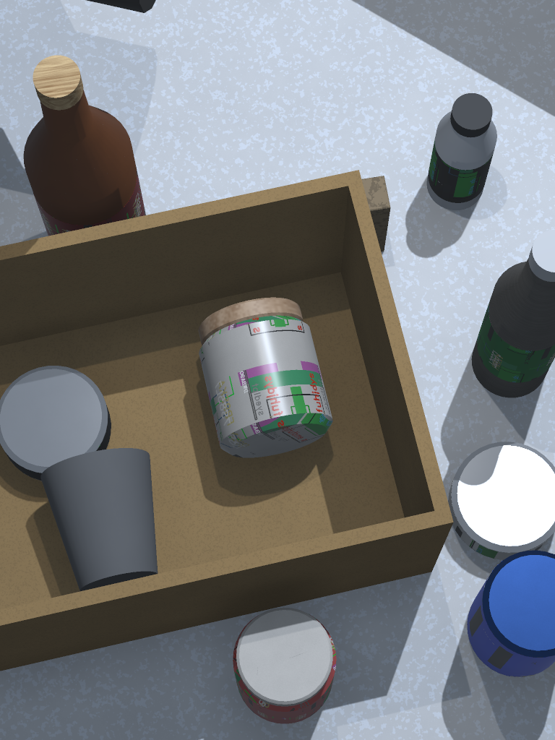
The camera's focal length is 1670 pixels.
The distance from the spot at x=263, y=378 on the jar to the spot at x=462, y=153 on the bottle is 230 mm.
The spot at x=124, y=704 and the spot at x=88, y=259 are 328 mm apart.
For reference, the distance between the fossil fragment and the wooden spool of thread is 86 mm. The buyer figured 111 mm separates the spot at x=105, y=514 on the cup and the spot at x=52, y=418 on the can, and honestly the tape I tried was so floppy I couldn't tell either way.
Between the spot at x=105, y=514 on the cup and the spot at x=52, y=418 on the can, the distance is 104 mm.
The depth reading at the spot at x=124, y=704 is 1233 mm.
